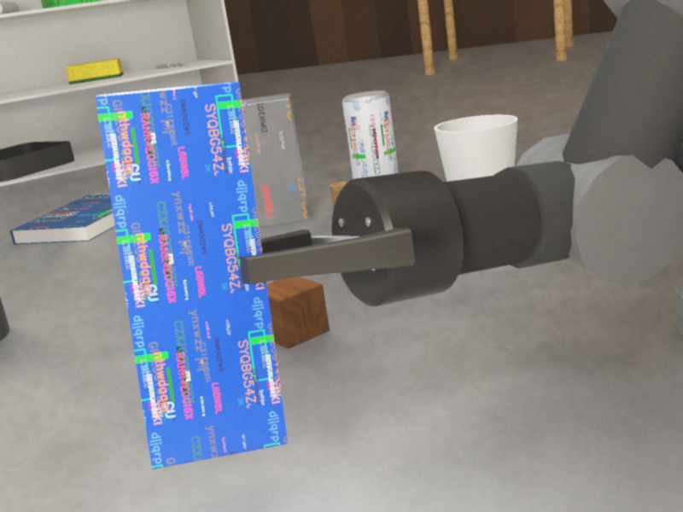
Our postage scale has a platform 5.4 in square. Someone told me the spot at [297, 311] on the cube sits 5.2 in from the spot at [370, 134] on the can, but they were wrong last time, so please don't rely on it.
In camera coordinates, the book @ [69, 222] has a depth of 41.6 in.
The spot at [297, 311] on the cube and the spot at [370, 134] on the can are 20.4 in apart.
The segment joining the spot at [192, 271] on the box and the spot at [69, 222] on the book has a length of 29.1 in.
